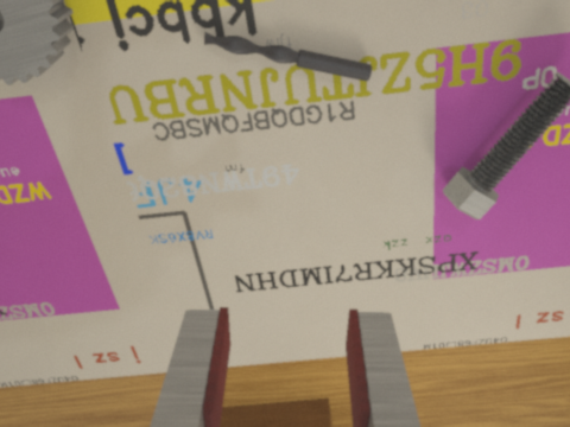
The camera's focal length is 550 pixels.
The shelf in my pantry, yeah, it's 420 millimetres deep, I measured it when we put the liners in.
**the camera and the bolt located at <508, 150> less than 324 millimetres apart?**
Yep

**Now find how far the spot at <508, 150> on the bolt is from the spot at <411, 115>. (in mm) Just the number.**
52

